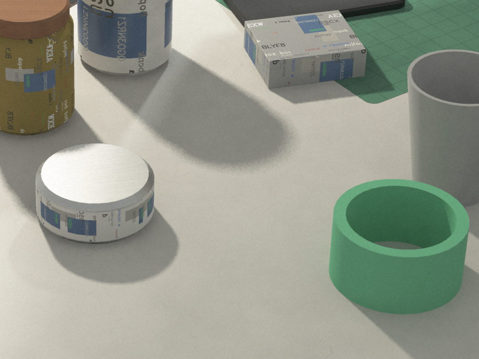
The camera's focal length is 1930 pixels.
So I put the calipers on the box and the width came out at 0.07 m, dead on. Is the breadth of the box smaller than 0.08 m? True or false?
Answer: true
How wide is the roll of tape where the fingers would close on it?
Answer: 0.07 m wide.
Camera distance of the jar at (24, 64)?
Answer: The depth is 1.1 m.
